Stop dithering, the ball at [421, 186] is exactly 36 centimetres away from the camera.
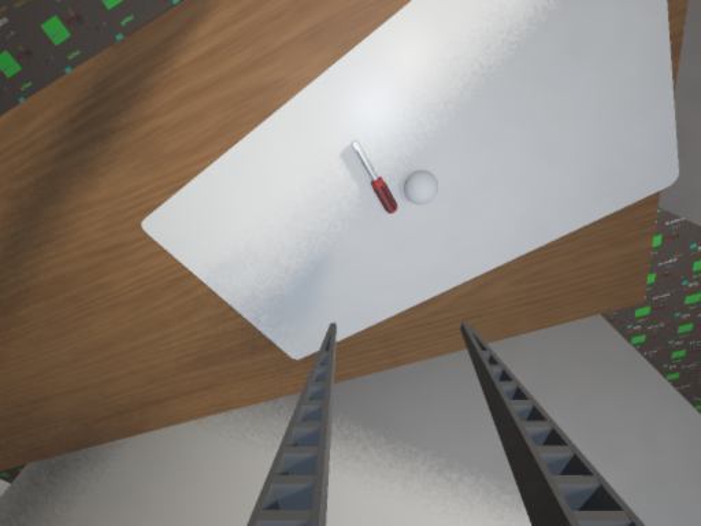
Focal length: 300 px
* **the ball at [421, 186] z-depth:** 36 centimetres
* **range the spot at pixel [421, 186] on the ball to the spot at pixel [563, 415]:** 53 centimetres
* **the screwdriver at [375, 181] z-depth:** 38 centimetres
